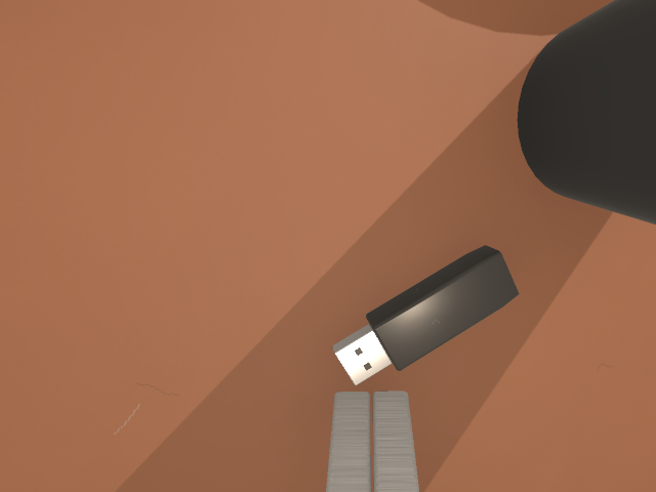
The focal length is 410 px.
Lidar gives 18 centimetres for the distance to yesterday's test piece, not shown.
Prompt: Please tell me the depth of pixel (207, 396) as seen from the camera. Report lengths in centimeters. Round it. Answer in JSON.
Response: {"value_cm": 12}

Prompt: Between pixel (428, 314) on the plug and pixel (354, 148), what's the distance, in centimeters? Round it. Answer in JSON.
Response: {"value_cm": 5}

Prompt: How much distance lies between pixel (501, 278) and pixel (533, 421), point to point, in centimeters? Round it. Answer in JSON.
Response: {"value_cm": 6}

